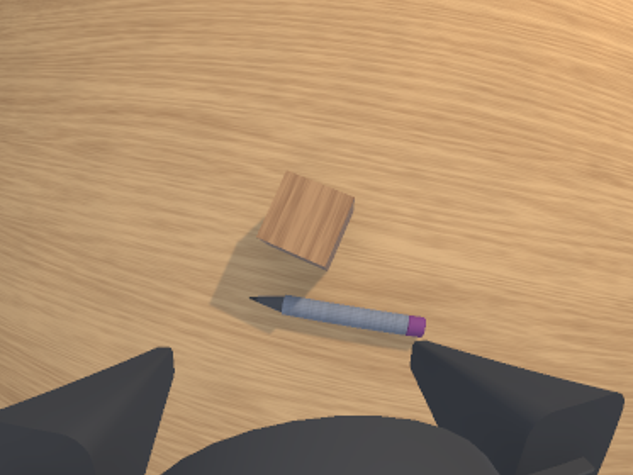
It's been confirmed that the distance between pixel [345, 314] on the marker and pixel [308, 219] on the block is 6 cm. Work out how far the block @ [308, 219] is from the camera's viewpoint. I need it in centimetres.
The depth is 22.1 cm.
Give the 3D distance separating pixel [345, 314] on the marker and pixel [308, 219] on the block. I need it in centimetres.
The stated value is 6 cm.
